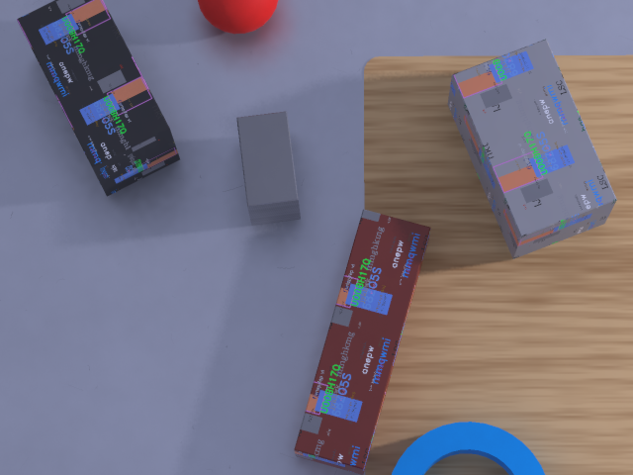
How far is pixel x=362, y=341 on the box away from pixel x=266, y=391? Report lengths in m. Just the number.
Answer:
0.08
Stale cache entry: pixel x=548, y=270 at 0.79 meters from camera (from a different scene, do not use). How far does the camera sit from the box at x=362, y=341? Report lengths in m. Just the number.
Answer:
1.42
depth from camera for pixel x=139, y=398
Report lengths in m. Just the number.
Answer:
1.45
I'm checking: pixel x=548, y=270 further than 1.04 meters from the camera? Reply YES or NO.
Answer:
YES
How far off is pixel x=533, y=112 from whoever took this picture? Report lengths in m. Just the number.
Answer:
1.42
